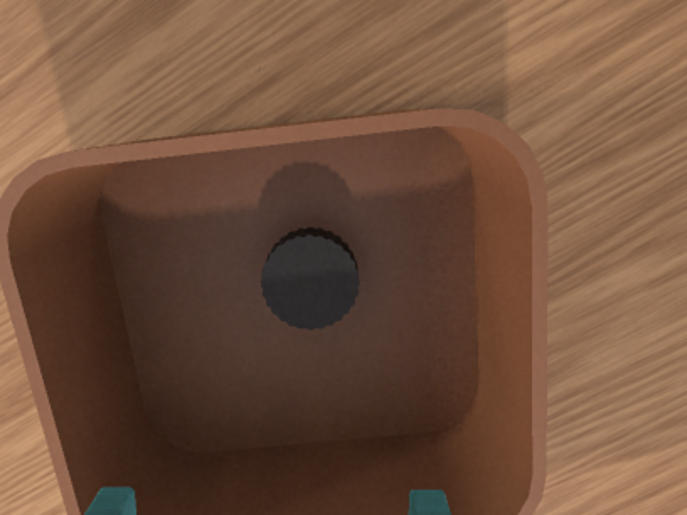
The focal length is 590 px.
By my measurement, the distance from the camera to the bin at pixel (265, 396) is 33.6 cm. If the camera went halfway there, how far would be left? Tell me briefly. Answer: It works out to 16.8 cm.
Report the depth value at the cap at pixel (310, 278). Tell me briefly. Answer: The z-distance from the camera to the cap at pixel (310, 278) is 29.7 cm.
